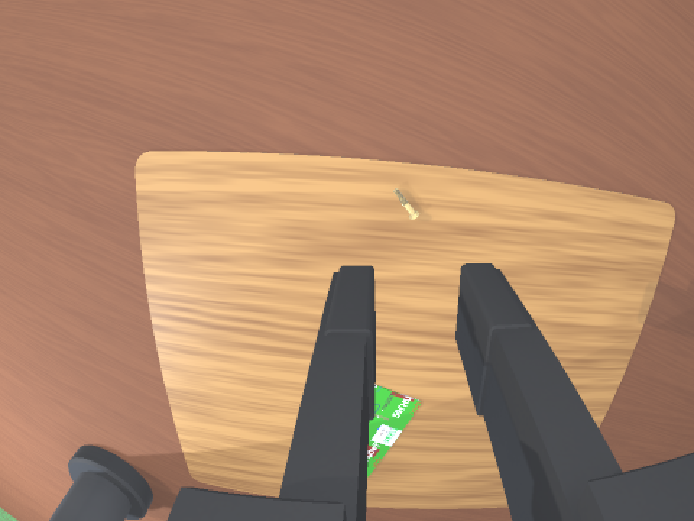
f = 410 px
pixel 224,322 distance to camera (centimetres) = 23.5
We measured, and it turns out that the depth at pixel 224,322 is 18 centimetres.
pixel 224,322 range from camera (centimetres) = 18
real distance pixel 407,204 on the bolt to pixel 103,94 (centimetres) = 14.2
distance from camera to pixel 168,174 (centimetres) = 15.8
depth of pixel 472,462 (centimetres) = 20.1
